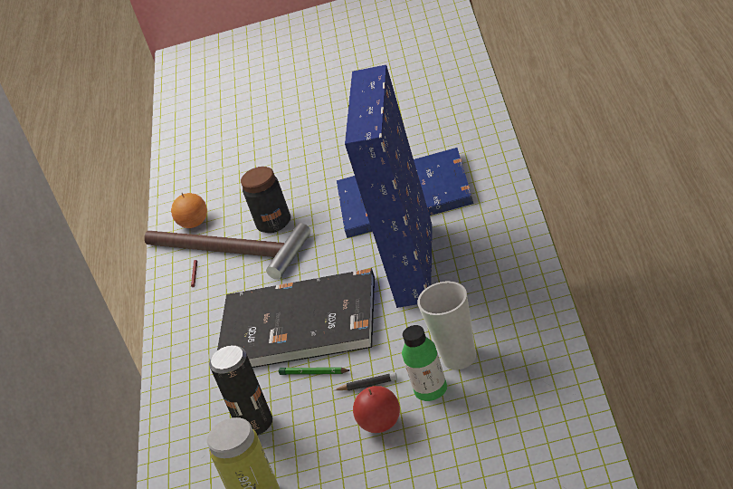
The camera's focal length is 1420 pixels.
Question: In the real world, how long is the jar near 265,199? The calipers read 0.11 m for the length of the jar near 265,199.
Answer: 0.11 m

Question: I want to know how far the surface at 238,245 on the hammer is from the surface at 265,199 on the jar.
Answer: 0.09 m

